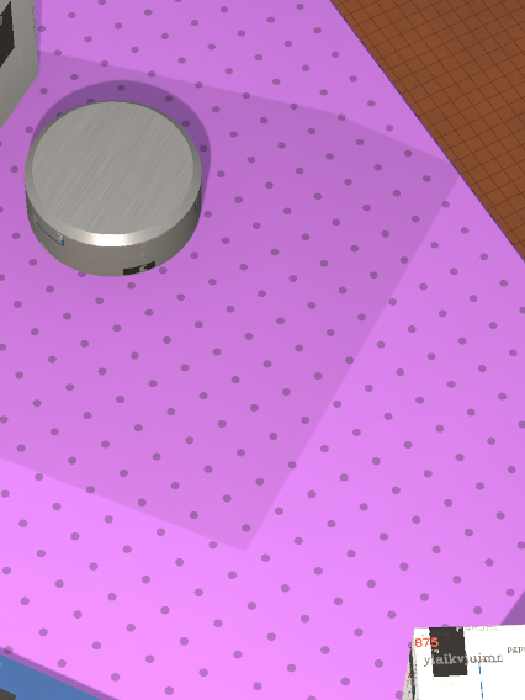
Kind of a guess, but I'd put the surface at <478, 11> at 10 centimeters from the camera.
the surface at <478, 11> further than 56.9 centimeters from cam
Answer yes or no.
yes
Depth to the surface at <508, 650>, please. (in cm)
The camera is 106.2 centimeters from the surface at <508, 650>.
